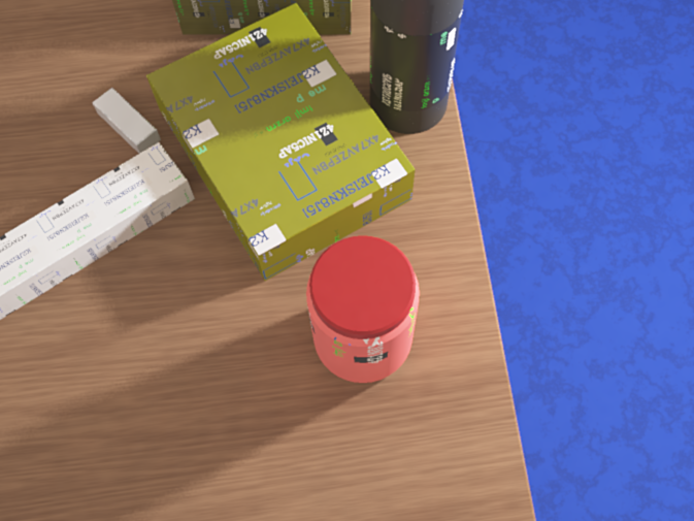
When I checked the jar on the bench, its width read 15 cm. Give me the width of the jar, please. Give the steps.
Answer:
Real size ≈ 15.0 cm (as stated)
No estimate is needed, so the answer is 15.0 cm.
